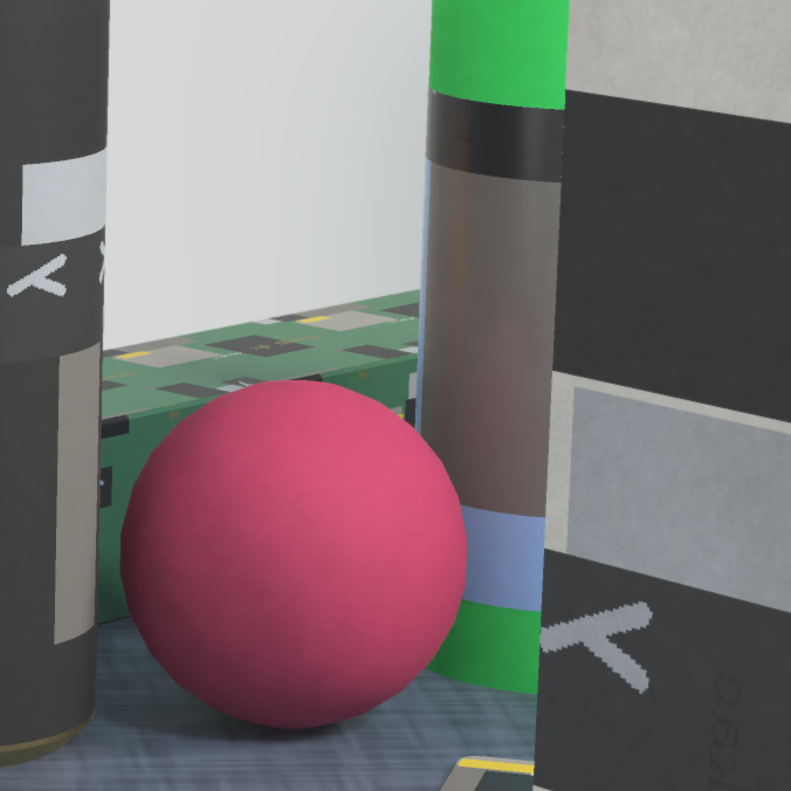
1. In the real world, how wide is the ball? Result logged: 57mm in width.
57mm
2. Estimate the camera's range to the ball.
645mm
